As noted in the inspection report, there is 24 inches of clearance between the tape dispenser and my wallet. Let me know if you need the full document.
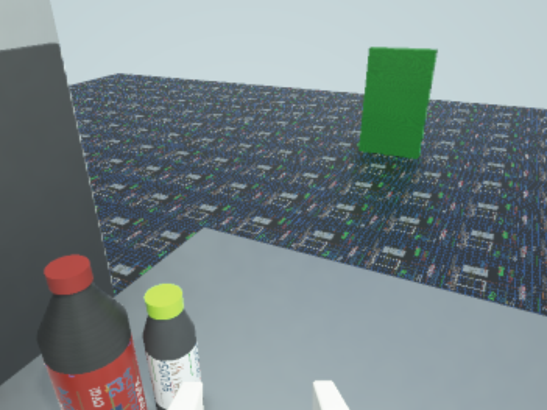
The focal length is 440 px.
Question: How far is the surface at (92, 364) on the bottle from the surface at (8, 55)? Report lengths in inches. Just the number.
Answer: 21

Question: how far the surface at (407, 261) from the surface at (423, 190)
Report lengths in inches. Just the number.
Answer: 29.7

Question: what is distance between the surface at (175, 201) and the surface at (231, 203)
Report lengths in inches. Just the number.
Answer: 12.2

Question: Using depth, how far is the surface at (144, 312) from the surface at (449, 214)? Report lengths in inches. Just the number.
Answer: 79.6

